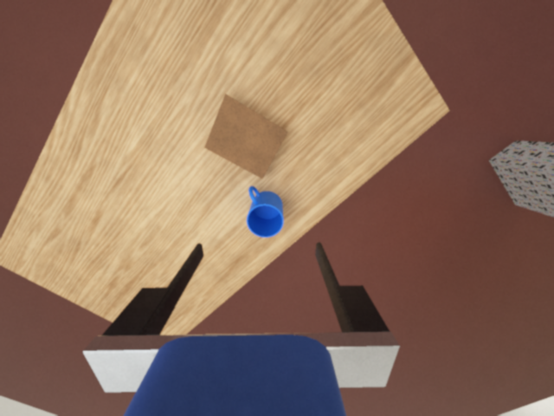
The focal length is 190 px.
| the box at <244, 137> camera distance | 42.2 cm |
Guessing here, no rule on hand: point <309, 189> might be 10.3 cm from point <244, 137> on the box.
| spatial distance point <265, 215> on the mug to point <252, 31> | 41.2 cm |
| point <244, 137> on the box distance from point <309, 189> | 21.5 cm |
